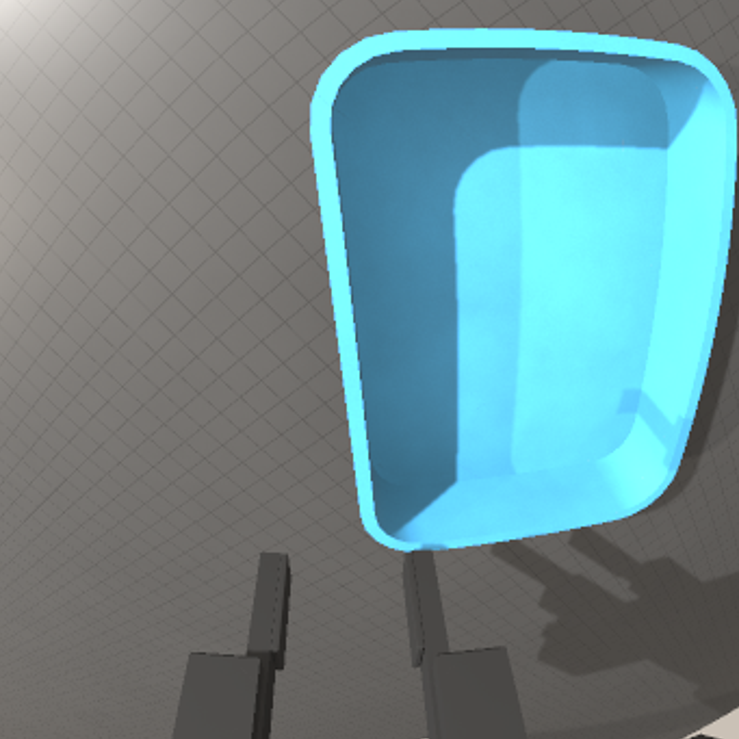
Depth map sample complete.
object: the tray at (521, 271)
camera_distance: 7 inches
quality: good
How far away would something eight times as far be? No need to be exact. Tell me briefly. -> It works out to 56 inches.
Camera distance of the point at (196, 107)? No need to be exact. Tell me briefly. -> It's 6 inches away.
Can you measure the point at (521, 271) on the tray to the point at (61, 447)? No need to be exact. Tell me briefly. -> 9 inches
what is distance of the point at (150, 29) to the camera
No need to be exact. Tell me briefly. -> 5 inches from the camera.
